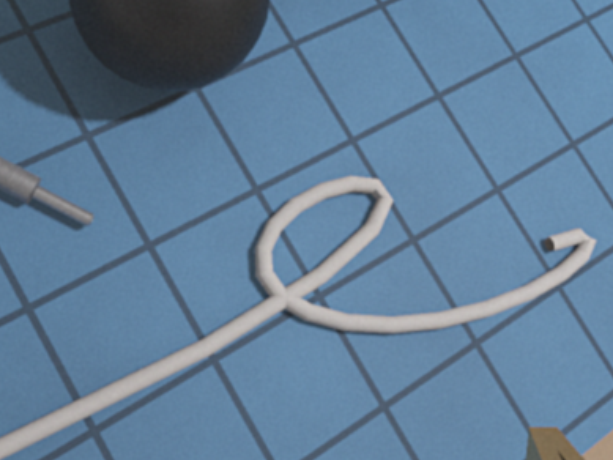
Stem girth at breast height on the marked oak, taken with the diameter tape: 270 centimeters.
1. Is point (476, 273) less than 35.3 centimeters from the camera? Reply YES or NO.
YES.
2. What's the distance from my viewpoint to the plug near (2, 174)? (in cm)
22.7 centimeters.
